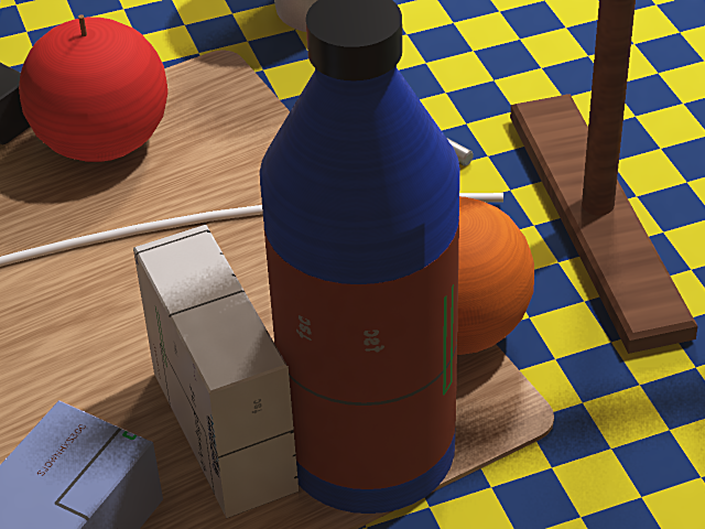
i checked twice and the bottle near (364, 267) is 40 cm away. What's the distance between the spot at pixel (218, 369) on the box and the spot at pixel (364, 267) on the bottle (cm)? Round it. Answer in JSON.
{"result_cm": 6}
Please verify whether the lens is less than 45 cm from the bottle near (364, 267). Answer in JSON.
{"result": true}
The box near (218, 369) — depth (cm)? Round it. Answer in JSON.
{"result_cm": 44}
